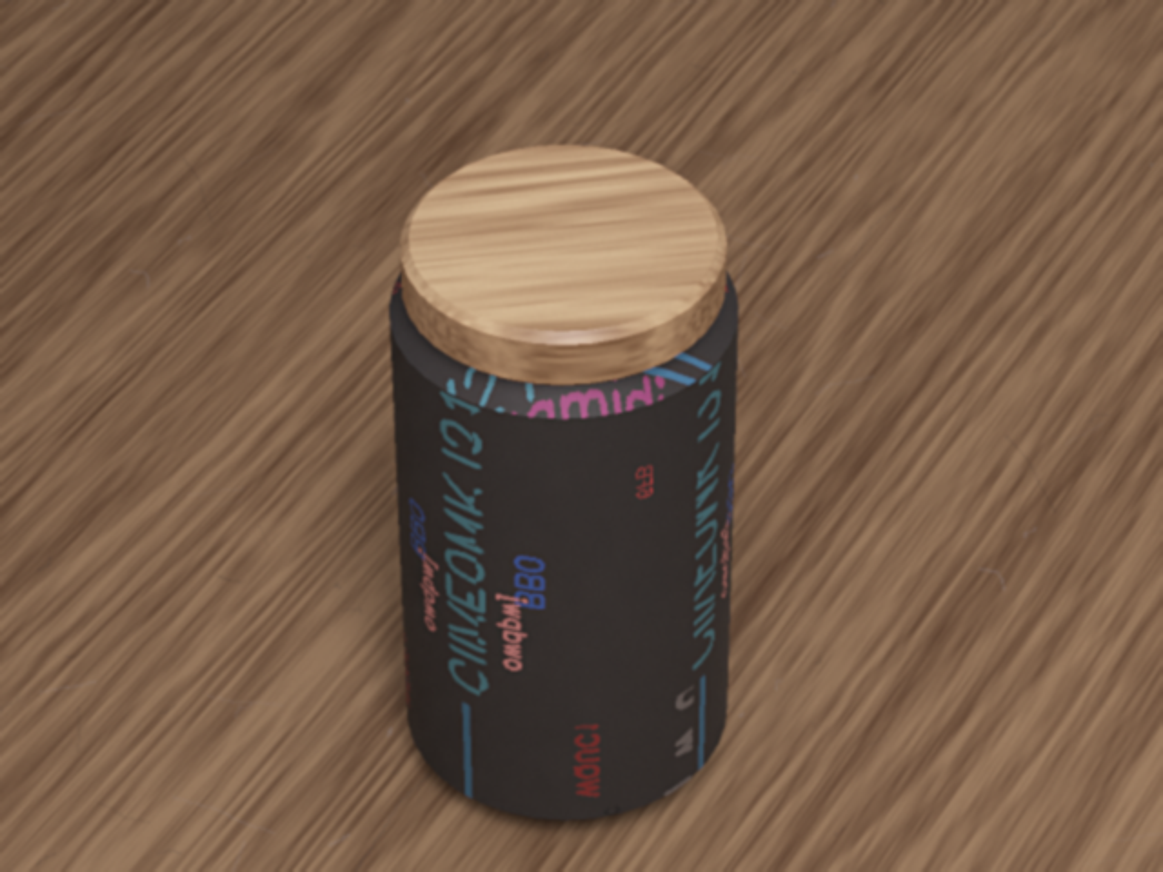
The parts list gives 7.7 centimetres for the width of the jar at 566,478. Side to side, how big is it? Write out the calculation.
Physical span ≈ 7.7 cm (as stated)
No estimate is needed, so the answer is 7.7 cm.
